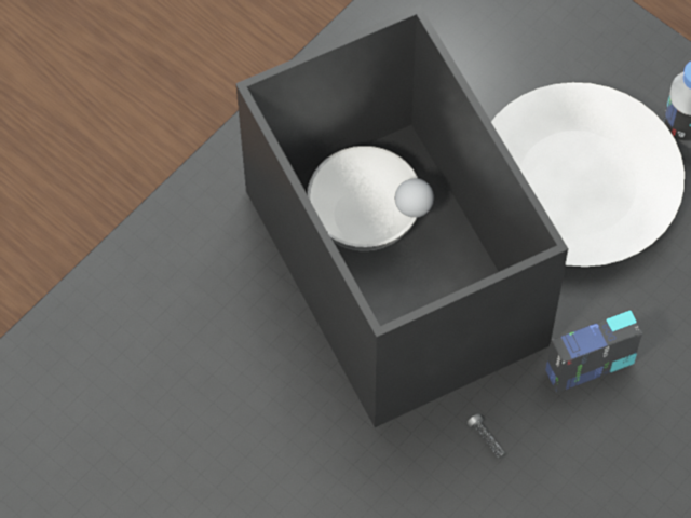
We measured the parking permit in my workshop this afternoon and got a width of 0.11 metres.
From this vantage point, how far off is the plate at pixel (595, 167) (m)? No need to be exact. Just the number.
2.3
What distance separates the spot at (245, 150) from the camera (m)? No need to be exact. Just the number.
2.2
